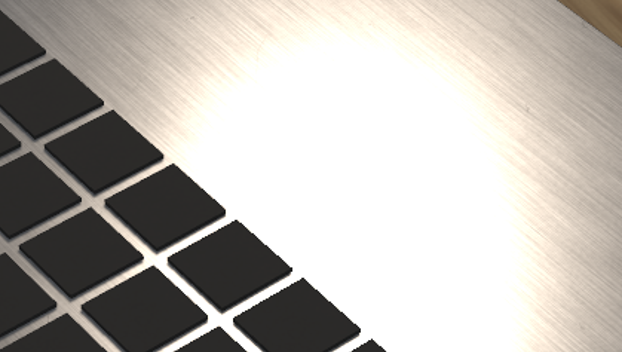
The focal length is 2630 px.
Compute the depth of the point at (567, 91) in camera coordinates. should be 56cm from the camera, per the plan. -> Roughly 51.1cm.
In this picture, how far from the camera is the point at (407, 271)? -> Maybe 47.4cm.
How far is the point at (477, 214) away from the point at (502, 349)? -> About 3.4cm apart.
